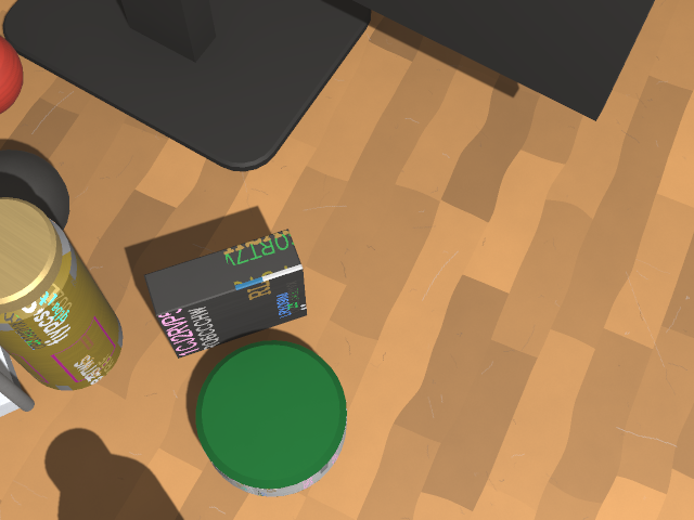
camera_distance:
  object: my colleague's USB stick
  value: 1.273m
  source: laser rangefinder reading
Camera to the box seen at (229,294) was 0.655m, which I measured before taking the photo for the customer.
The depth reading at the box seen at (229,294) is 0.655m.
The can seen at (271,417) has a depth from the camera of 0.673m.
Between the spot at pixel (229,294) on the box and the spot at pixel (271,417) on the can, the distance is 0.094m.
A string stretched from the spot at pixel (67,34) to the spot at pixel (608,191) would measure 0.485m.
